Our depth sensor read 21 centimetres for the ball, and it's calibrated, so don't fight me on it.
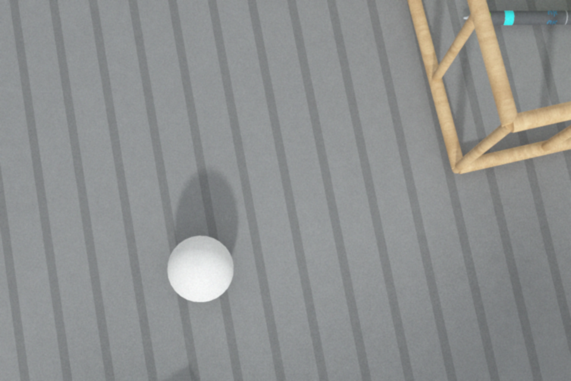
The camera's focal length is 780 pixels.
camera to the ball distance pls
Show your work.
Distance = 21.0 cm (your figure)
There's nothing to calculate: the depth is 21.0 cm.
